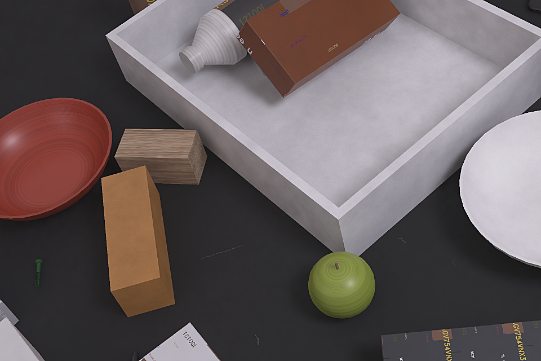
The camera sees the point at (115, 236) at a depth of 80.4 cm.
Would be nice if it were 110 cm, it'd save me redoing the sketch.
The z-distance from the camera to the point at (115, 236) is 80.4 cm.
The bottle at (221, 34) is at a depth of 94.5 cm.
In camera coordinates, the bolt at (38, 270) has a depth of 85.4 cm.
